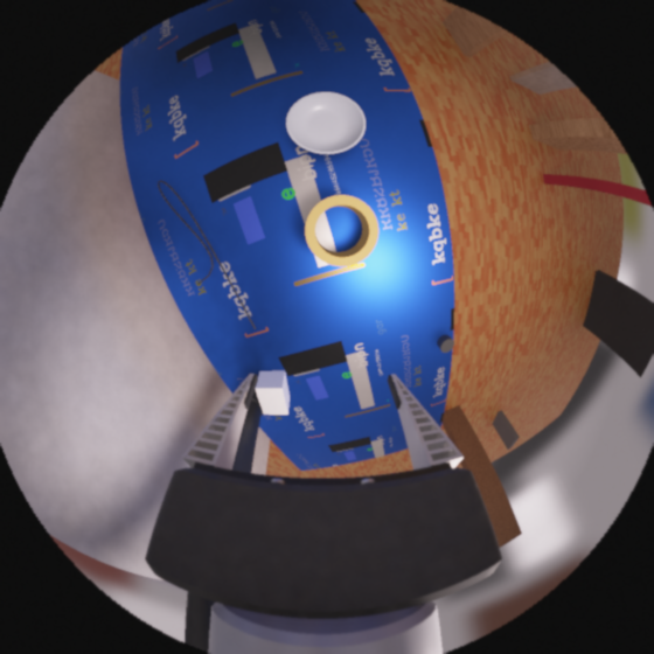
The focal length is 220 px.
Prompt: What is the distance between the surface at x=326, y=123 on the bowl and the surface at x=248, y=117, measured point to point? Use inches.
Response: roughly 5 in

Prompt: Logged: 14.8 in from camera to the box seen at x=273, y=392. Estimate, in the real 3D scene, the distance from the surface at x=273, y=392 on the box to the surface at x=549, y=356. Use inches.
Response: Straight line: 99.4 in.

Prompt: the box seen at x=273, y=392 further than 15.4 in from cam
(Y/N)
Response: N

